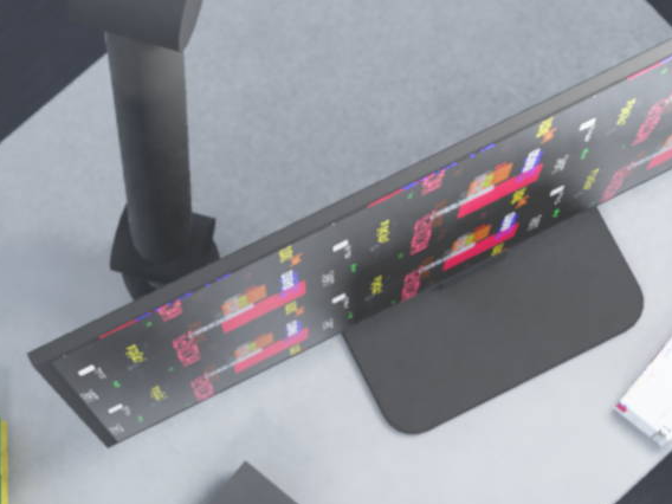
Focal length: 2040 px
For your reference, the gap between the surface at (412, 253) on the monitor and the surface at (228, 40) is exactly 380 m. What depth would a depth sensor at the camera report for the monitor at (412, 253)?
That's 1283 mm.
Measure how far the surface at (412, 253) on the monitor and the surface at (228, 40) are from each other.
Roughly 381 mm. The 380 m figure must have the wrong number or unit.
